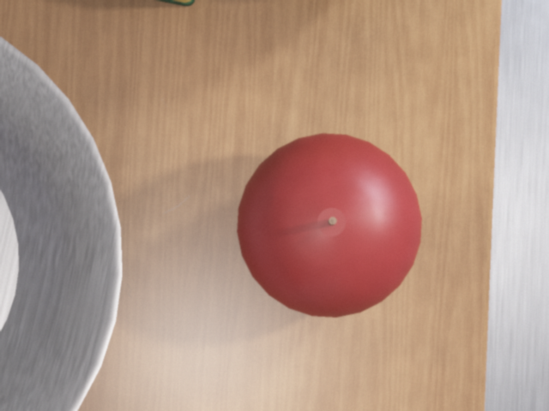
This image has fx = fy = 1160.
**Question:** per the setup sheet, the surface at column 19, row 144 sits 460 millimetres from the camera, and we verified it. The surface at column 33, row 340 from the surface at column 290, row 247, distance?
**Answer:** Straight line: 119 millimetres.

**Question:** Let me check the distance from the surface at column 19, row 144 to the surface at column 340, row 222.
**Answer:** Straight line: 139 millimetres.

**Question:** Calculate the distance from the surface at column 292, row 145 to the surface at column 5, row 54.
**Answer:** I get 119 millimetres.

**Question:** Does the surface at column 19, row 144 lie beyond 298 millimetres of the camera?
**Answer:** Yep.

